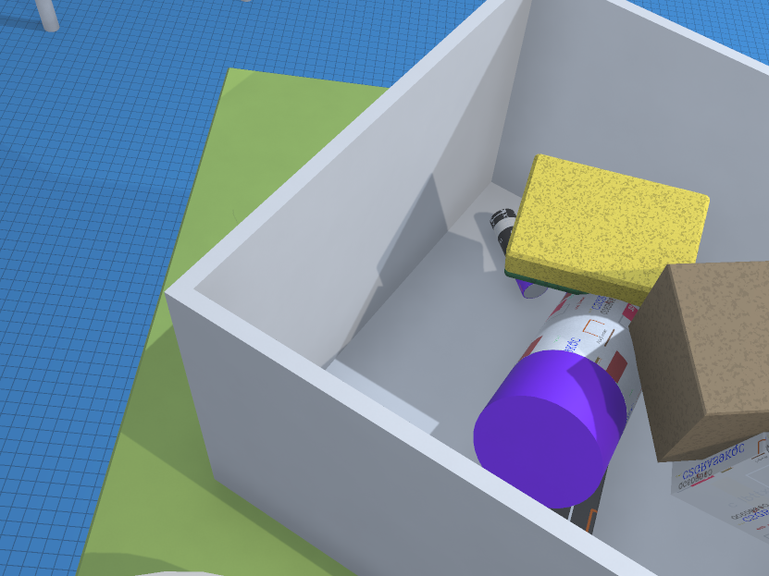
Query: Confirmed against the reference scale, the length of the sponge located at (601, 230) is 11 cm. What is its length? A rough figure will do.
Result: 11 cm
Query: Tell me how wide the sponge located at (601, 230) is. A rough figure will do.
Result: 8 cm
